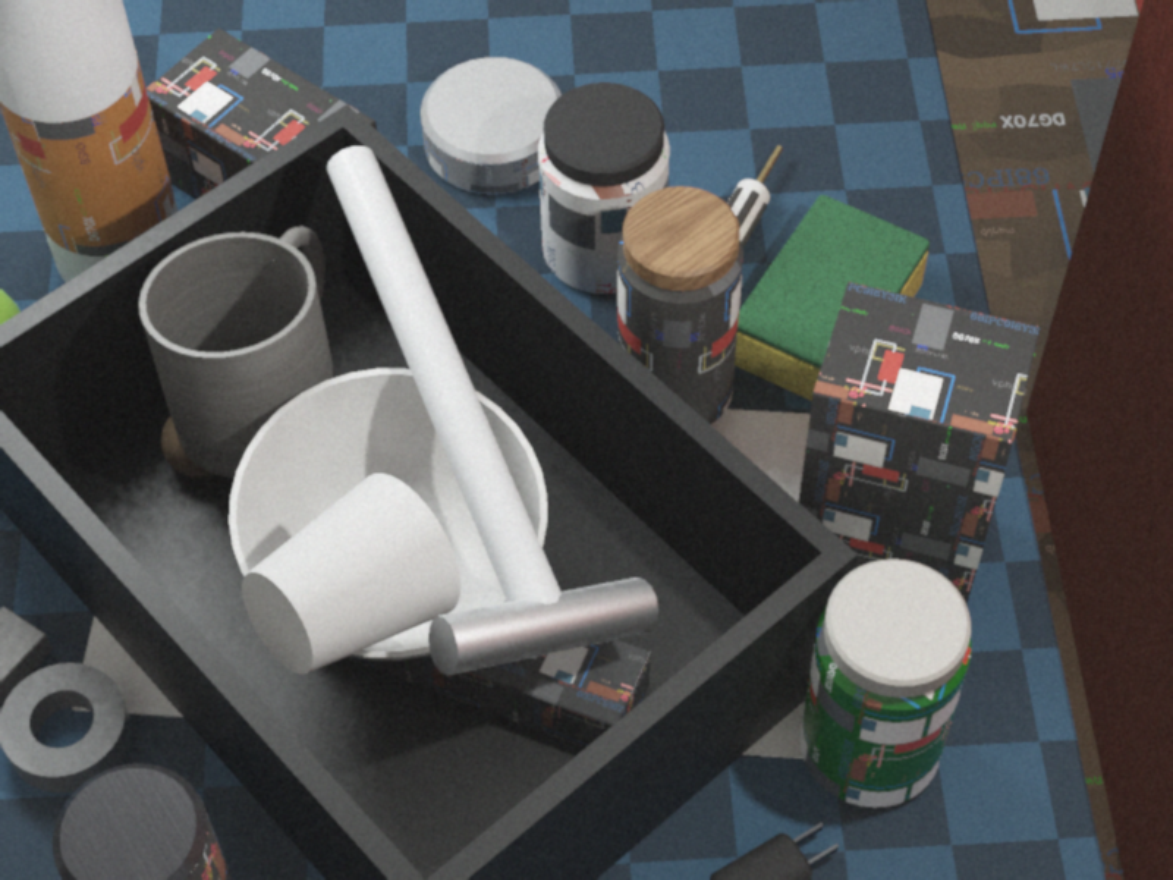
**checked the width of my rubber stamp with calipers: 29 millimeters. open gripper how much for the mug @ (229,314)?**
~85 millimeters

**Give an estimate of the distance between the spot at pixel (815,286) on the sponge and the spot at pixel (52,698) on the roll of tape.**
~462 millimeters

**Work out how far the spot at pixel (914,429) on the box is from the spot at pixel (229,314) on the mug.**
~373 millimeters

